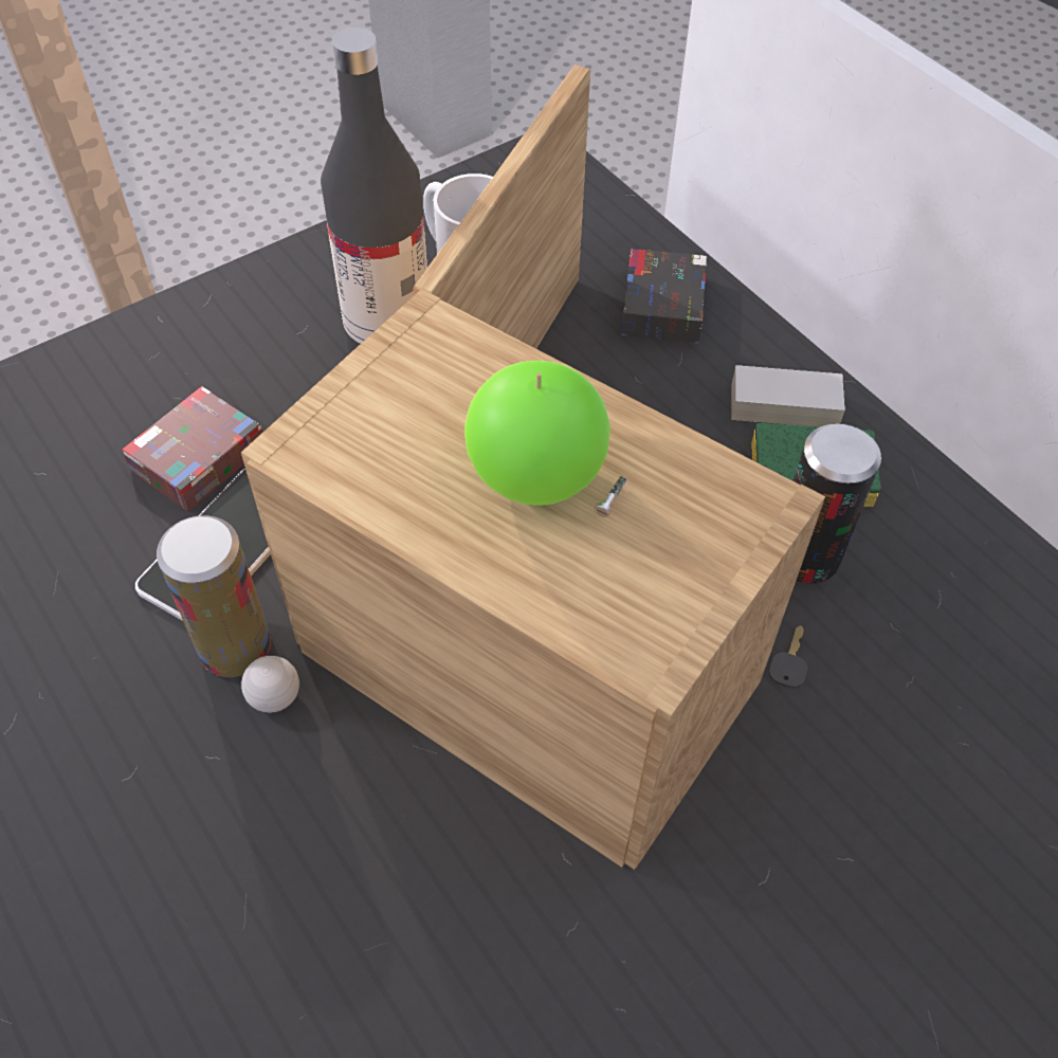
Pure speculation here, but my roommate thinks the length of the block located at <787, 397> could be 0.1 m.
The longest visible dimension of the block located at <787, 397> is 0.093 m.
